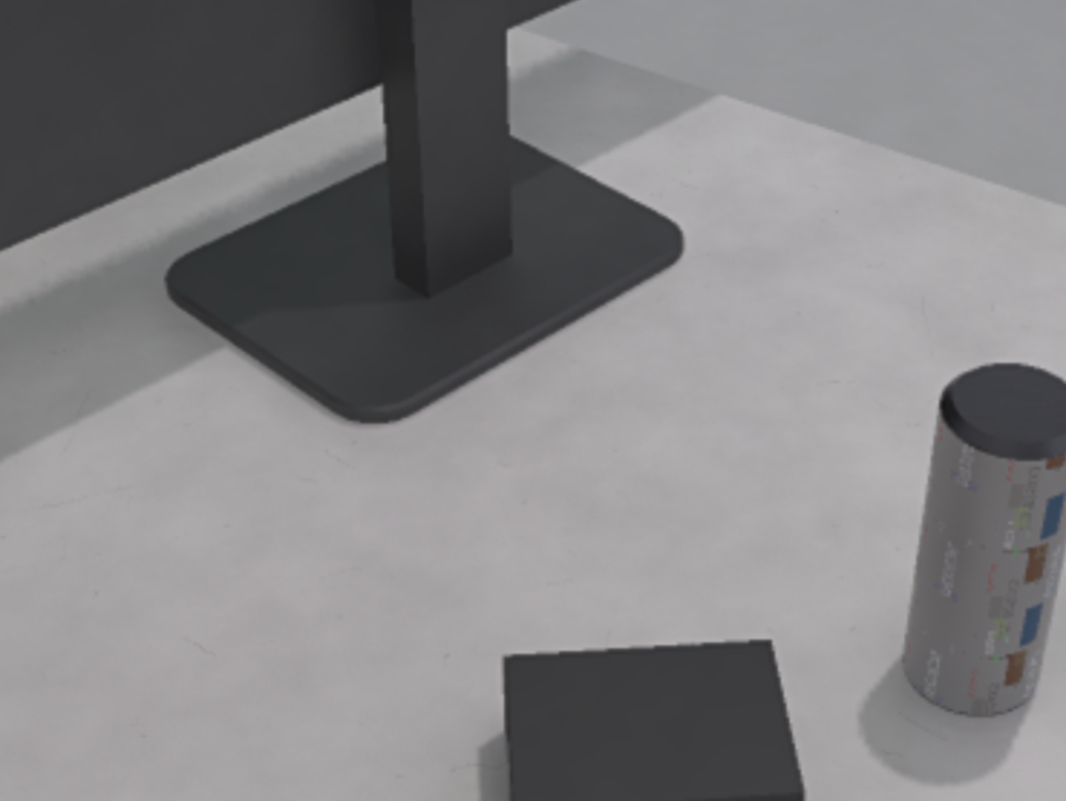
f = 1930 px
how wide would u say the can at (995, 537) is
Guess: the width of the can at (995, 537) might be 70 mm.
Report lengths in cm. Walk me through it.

Depth: about 68.9 cm
Endpoints: (923, 525), (1064, 553)
Apparent size = sqrt((1064 - 923)^2 + (553 - 525)^2) = 144 px
Actual size = depth * apparent size / focal length = 68.9 * 144 / 1930 = 5.1 cm
